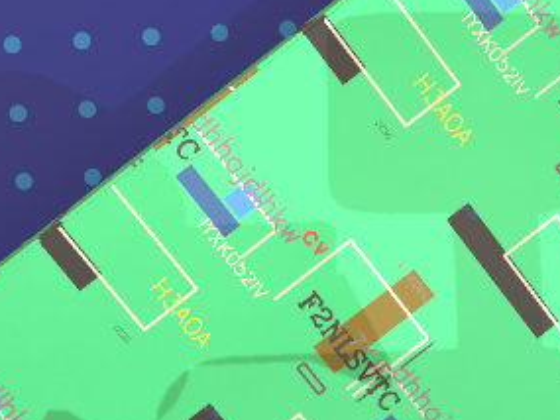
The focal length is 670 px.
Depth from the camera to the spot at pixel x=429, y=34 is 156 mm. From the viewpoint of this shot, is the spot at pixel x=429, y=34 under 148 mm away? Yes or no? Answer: no
